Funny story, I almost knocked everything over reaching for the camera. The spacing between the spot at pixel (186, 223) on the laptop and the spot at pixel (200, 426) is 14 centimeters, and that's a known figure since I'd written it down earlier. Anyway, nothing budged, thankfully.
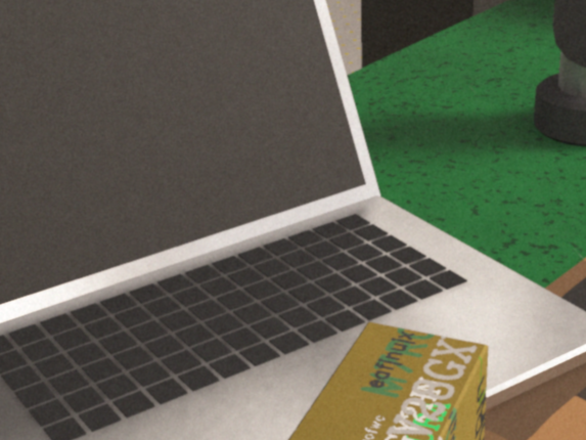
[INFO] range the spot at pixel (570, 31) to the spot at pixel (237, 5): 19.9 centimeters
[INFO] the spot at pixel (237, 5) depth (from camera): 57 centimeters
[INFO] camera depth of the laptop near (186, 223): 54.8 centimeters
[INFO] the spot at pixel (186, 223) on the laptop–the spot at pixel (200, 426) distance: 14 centimeters
